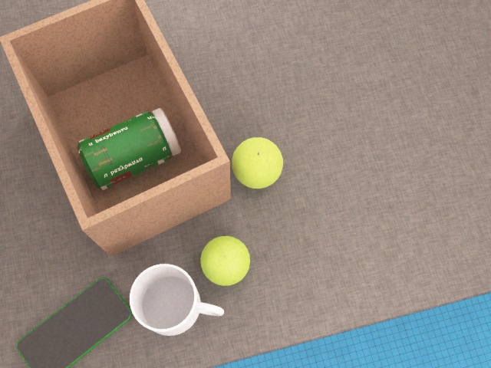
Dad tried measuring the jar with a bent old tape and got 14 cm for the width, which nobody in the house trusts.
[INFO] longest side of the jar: 13.4 cm
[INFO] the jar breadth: 7.8 cm
